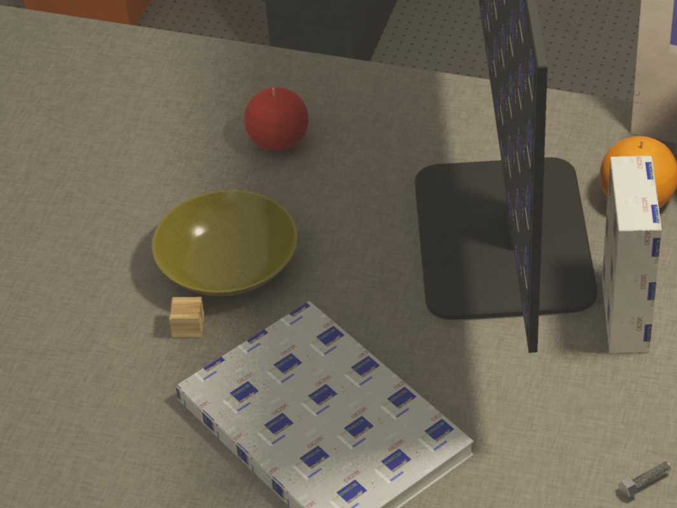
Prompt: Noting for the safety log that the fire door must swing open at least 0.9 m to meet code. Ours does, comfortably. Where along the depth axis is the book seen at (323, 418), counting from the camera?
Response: around 1.7 m

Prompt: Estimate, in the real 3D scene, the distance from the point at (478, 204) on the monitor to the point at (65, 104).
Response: around 0.5 m

